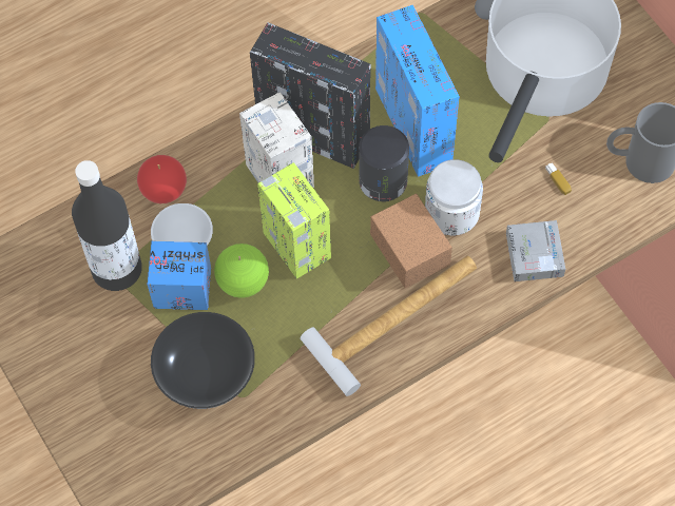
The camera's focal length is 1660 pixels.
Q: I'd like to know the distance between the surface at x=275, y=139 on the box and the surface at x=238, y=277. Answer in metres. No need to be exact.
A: 0.2 m.
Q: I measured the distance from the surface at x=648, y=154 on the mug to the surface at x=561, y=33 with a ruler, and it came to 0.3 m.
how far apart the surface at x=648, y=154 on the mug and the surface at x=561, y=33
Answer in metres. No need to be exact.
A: 0.3 m.
